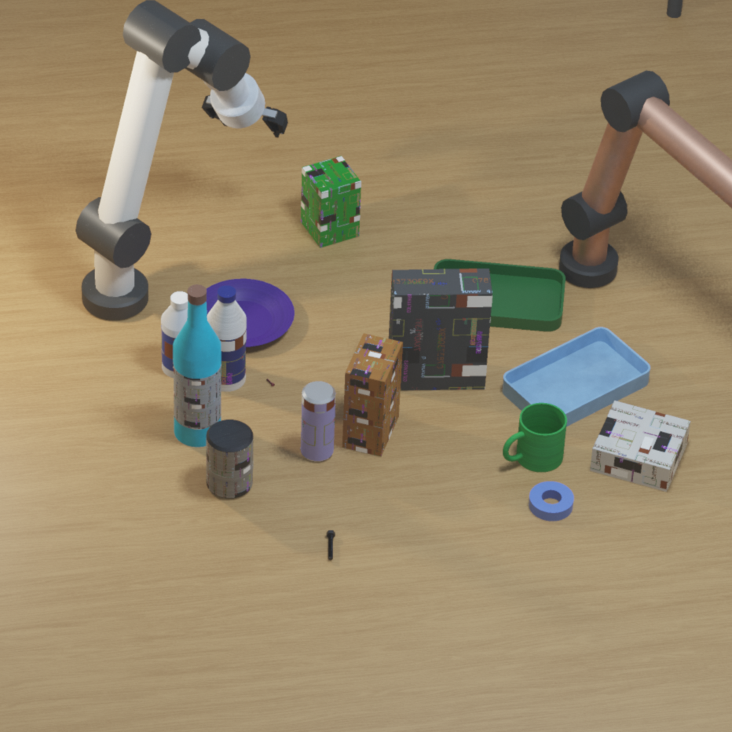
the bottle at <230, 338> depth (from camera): 518 centimeters
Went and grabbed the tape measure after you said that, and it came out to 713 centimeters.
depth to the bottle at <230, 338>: 713 centimeters
